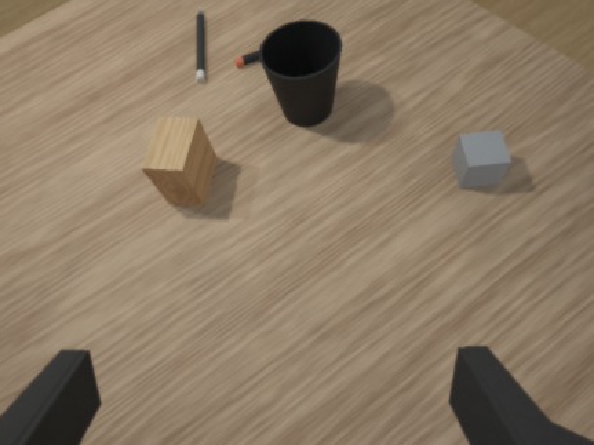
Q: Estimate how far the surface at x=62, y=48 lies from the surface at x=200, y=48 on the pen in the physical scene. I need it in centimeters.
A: 22 cm
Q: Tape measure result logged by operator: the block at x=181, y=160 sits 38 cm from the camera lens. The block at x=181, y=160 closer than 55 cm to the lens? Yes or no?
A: Yes
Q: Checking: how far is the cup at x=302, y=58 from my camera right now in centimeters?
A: 45.5 cm
